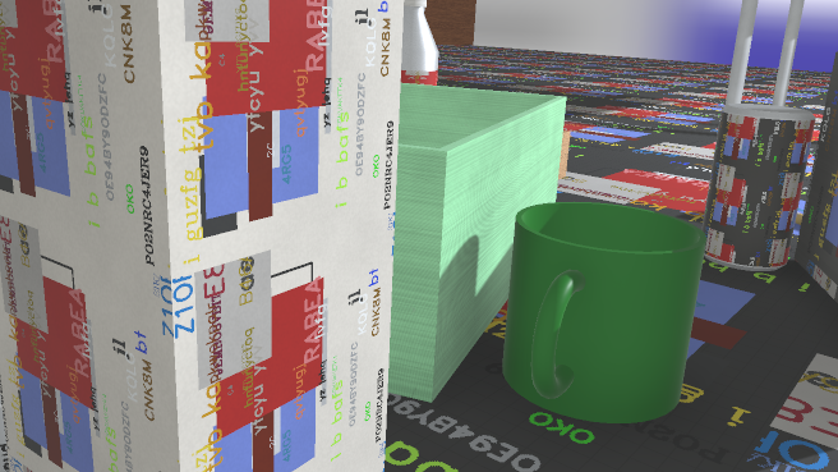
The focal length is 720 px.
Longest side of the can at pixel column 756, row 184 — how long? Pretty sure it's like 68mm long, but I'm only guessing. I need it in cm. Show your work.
Distance from the camera: about 53.9 cm
Endpoints: (742, 269), (770, 105)
Apparent size = sqrt((770 - 742)^2 + (269 - 105)^2) = 166 px
Actual size = distance from the camera * apparent size / focal length = 53.9 * 166 / 720 = 12.4 cm
